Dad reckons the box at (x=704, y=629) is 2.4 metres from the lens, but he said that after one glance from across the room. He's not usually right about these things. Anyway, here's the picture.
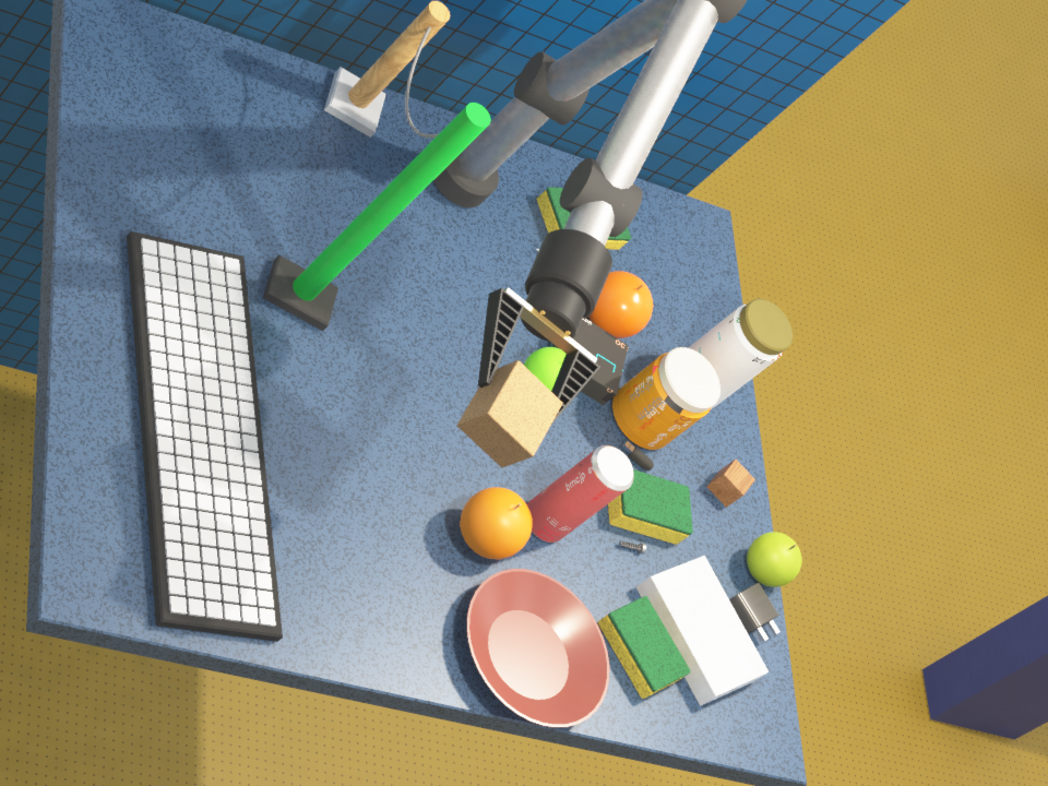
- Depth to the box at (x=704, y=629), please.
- Around 2.71 metres.
